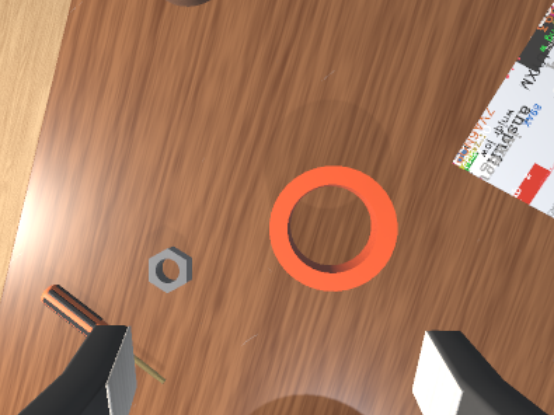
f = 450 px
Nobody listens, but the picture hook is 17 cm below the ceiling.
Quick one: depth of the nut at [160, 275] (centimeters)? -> About 44 cm
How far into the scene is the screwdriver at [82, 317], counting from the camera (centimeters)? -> About 44 cm
